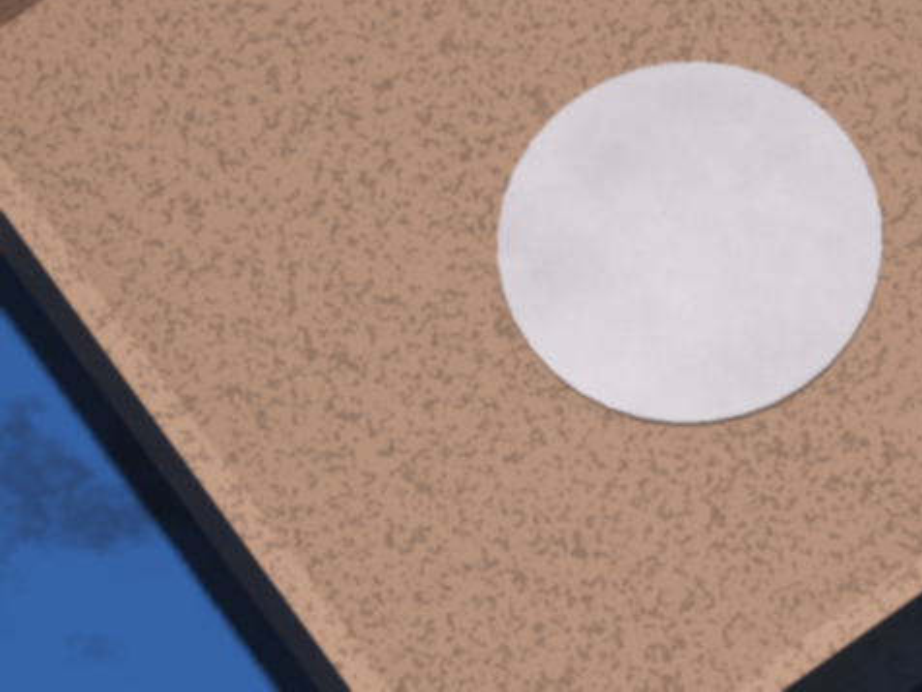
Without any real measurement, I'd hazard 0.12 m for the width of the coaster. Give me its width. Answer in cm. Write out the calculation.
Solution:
Distance from the camera ≈ 154.5 cm
Opposite edges: (498, 244), (880, 244)
Size in the image = 880 - 498 = 382 px
Focal length ≈ 5900 px
Actual size = distance from the camera * size in the image / focal length = 154.5 * 382 / 5900 = 10.0 cm
